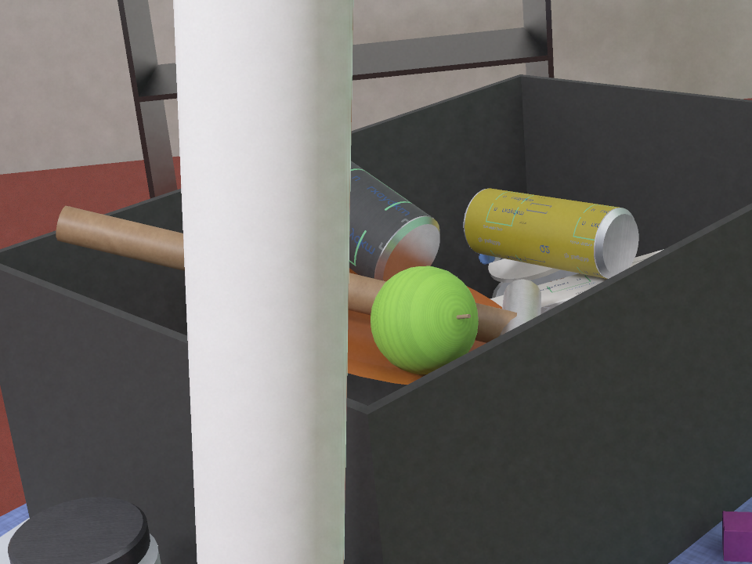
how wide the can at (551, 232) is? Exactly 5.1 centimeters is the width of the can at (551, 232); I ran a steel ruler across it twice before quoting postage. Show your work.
Physical span = 5.1 cm, as given
There's nothing to calculate: the width is 5.1 cm.
